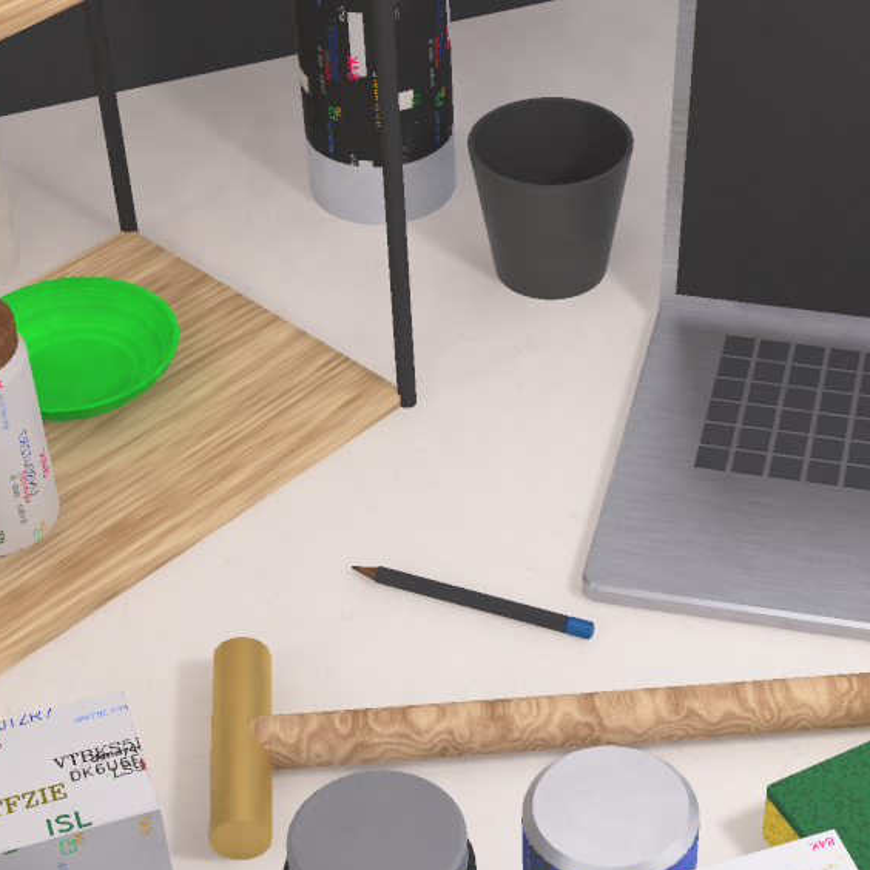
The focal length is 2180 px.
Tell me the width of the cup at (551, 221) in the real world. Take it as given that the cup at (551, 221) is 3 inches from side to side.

From what you told me, 3 inches.

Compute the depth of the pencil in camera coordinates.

The camera is 41 inches from the pencil.

